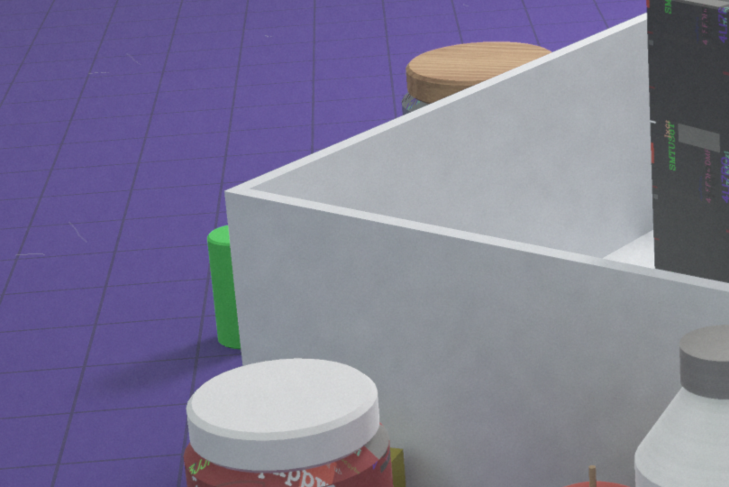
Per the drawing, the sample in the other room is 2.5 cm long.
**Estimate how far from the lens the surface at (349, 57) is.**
roughly 155.8 cm

